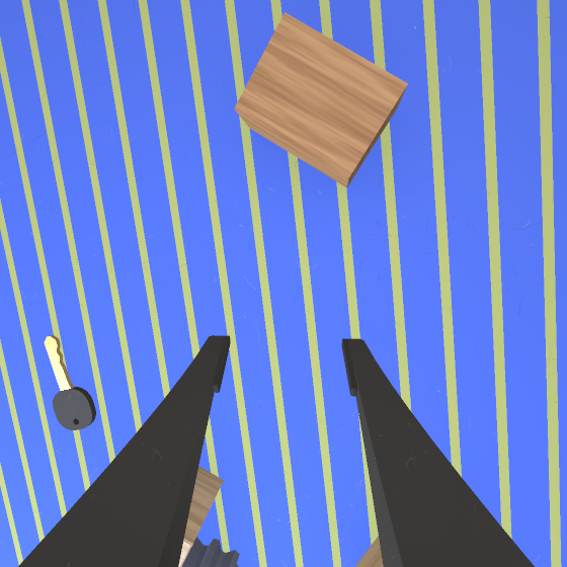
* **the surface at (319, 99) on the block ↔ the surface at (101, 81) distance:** 12cm
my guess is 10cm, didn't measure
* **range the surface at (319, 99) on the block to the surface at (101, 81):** 12cm
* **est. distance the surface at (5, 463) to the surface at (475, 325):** 29.9cm
